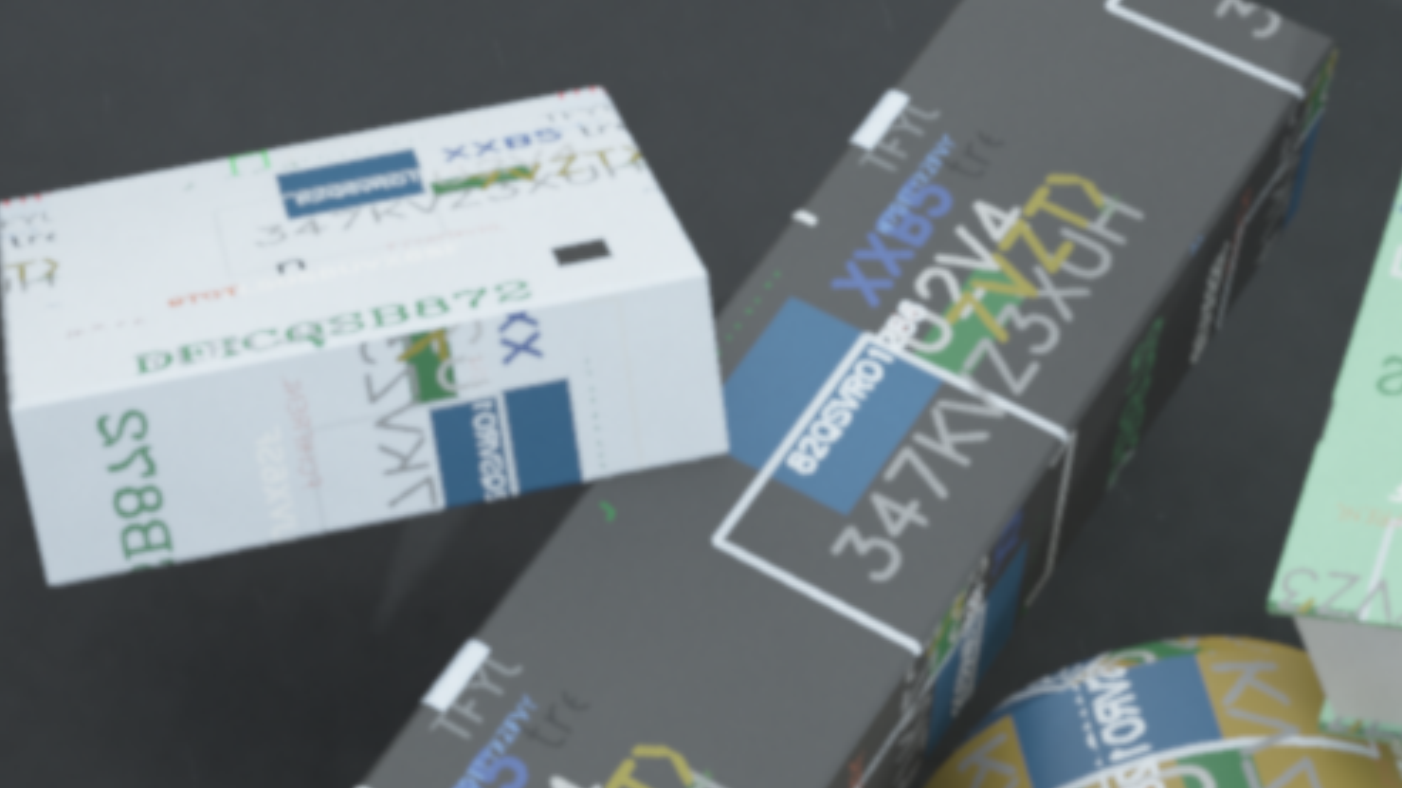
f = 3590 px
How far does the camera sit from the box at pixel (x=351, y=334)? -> 42.8 cm.
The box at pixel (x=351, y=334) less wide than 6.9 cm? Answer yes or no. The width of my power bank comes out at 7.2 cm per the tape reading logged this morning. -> No.
